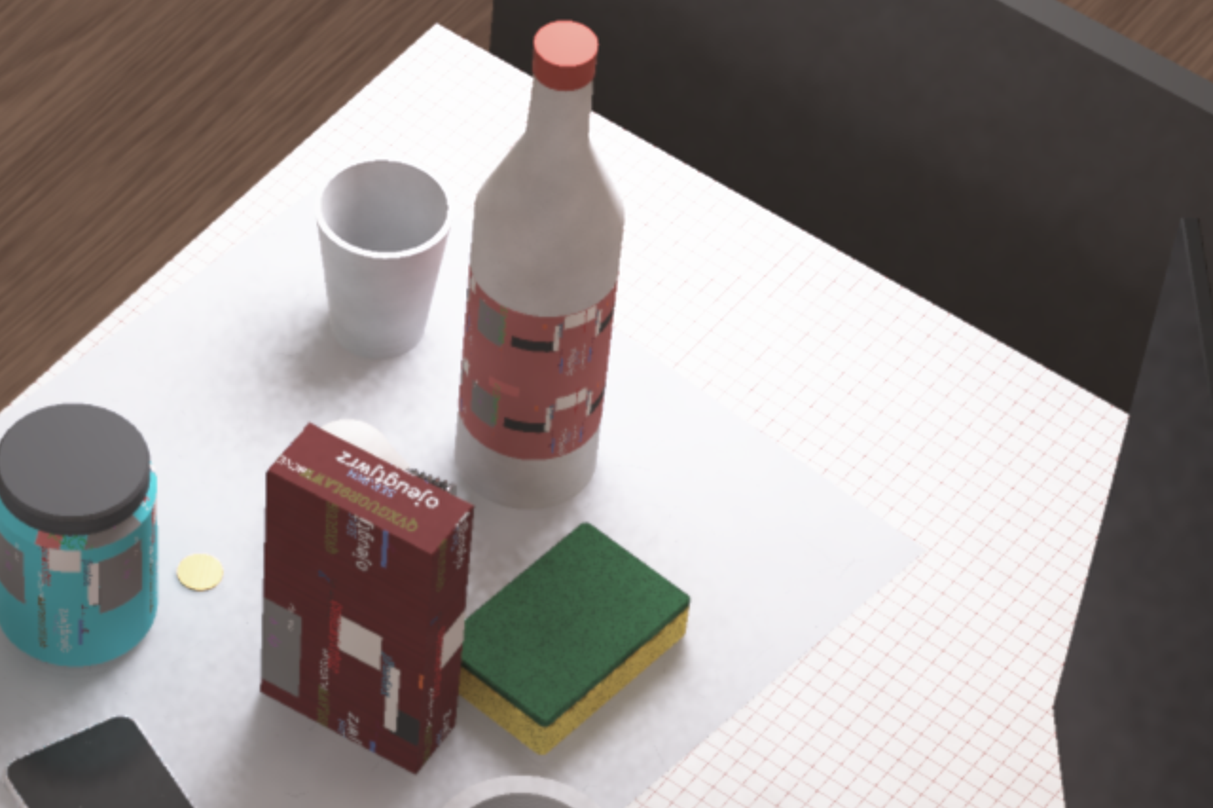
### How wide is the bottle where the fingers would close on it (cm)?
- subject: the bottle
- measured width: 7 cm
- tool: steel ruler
7 cm

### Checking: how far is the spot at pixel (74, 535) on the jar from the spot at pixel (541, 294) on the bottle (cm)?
about 25 cm

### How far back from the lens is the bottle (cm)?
about 207 cm

